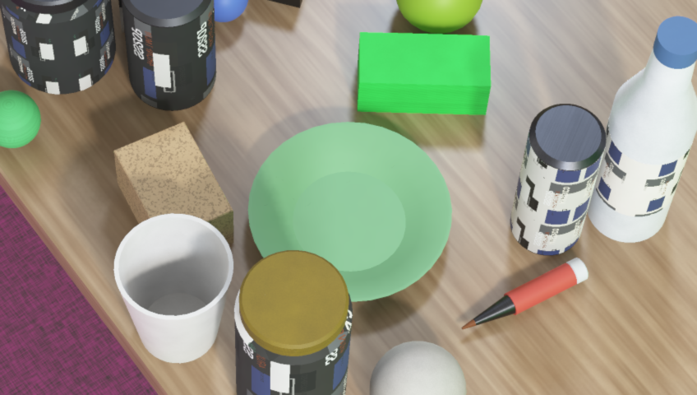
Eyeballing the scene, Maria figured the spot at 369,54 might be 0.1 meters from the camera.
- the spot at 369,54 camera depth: 1.58 meters.
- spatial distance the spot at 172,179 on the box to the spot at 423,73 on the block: 0.21 meters.
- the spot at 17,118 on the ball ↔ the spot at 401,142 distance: 0.28 meters.
